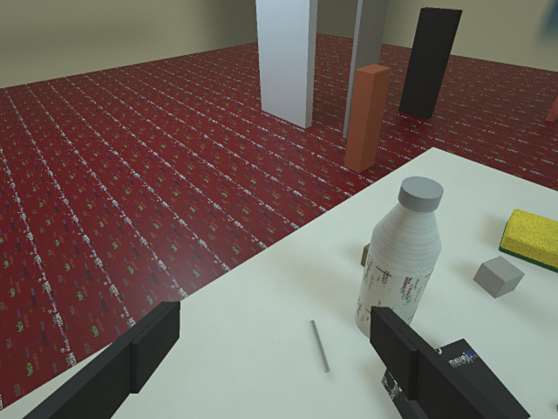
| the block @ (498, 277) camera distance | 351 millimetres. |
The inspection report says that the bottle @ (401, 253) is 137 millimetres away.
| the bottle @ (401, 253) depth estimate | 137 millimetres. |
